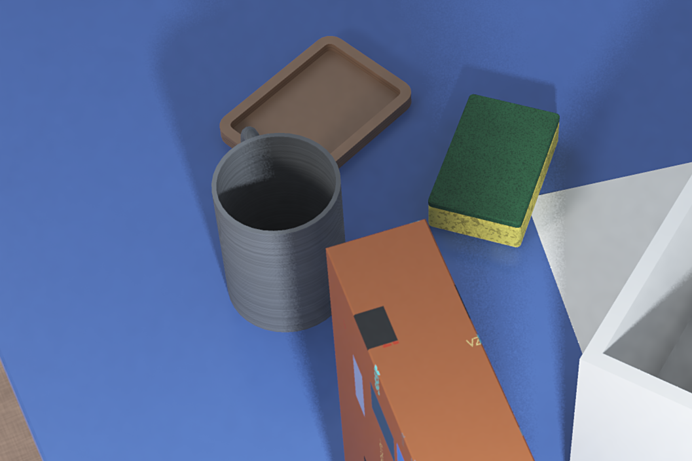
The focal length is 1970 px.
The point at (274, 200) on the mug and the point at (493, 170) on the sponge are 15 cm apart.
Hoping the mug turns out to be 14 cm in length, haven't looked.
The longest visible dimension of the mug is 13 cm.
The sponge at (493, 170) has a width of 7 cm.
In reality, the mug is 8 cm wide.
